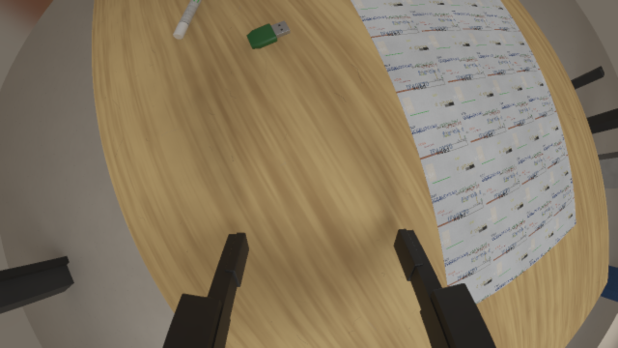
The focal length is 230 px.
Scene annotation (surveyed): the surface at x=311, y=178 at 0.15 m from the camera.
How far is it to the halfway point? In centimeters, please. 7.5 cm
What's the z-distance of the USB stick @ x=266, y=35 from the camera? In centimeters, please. about 15.1 cm
